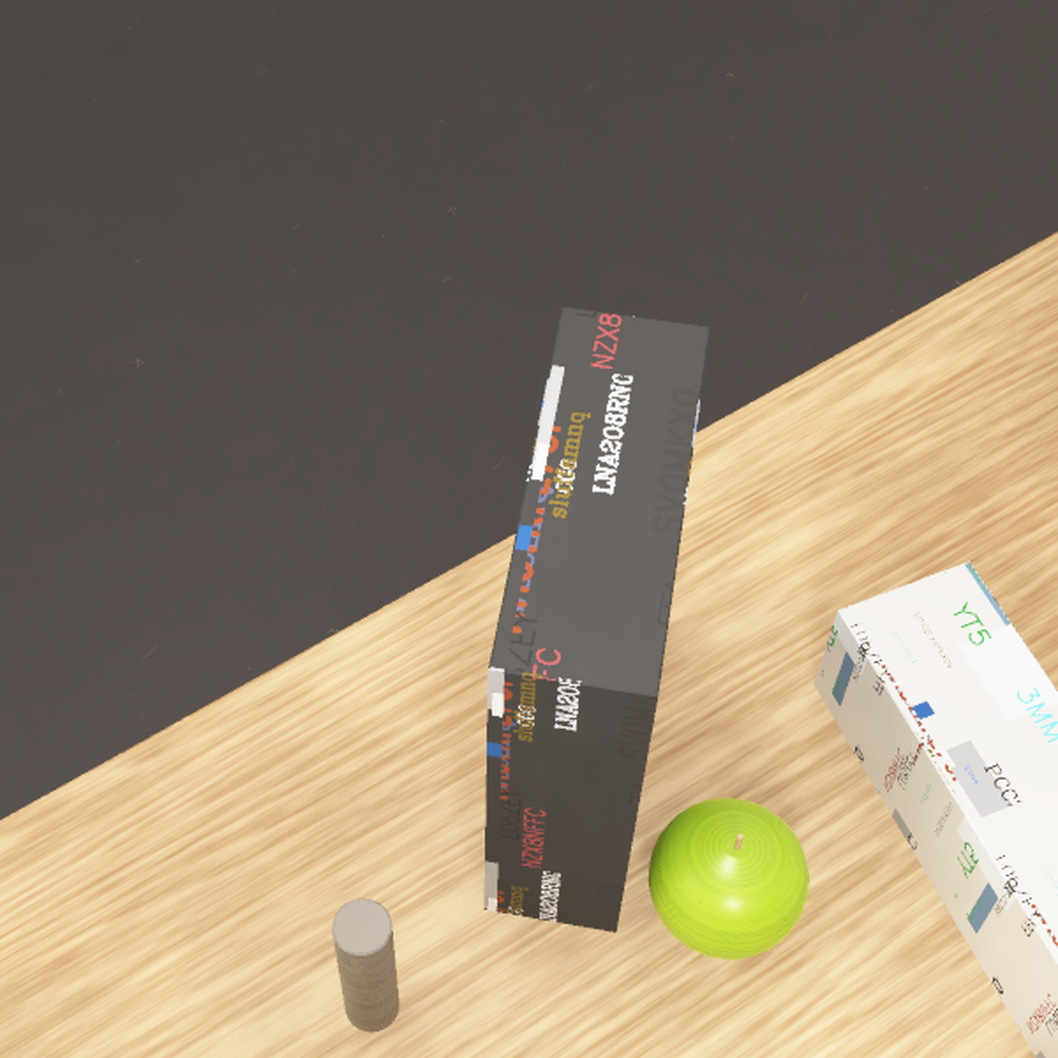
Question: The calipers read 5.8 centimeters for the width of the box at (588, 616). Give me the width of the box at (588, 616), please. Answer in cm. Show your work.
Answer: Physical span ≈ 5.8 cm (given)
There's nothing to calculate: the width is 5.8 cm.
